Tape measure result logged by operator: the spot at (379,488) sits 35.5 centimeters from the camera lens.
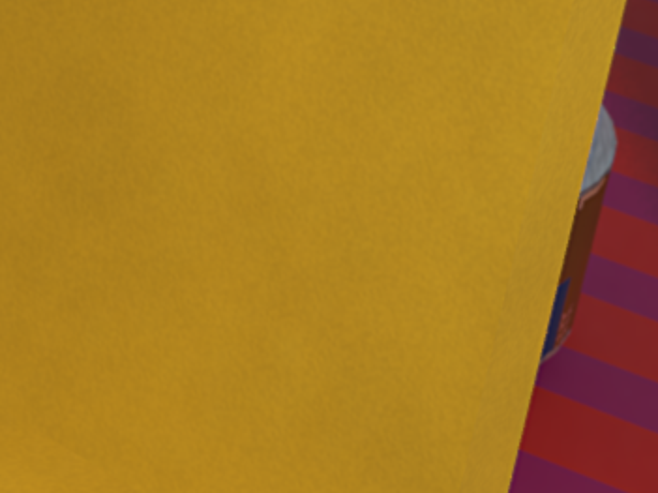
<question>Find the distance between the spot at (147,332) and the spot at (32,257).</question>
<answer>2.1 centimeters.</answer>
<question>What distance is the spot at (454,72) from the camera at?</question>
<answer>33.2 centimeters.</answer>
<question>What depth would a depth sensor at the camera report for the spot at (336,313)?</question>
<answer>35.2 centimeters.</answer>
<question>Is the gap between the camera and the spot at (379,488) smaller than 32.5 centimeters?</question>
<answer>No.</answer>
